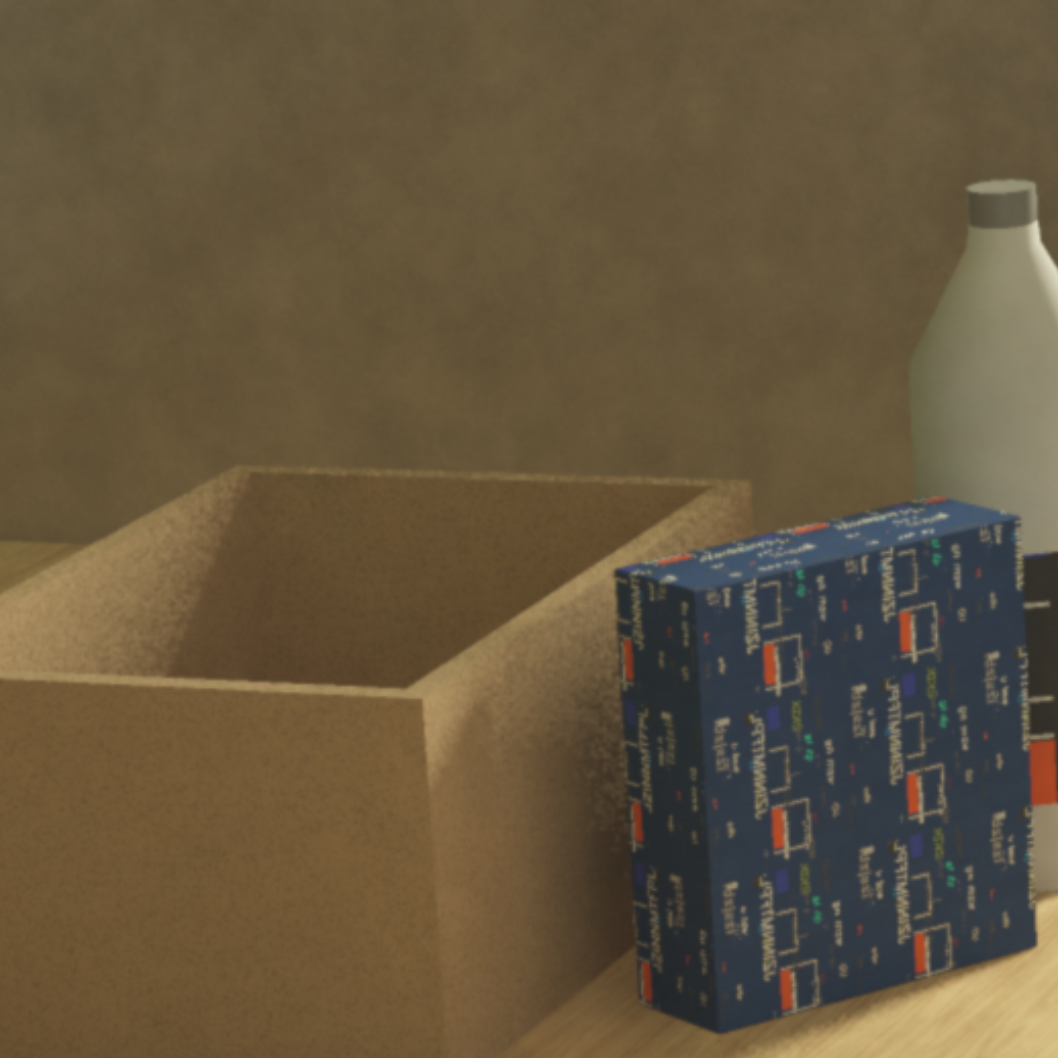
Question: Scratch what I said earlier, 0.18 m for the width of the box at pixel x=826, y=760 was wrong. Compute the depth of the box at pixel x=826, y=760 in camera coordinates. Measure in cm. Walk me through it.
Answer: Real size ≈ 18.0 cm
Opposite edges: (625, 777), (1027, 754)
Apparent size = √((1027 − 625)² + (777 − 754)²) = 403 px
Focal length ≈ 5990 px
Depth = focal length × real size / apparent size = 5990 × 18.0 / 403 = 267.5 cm
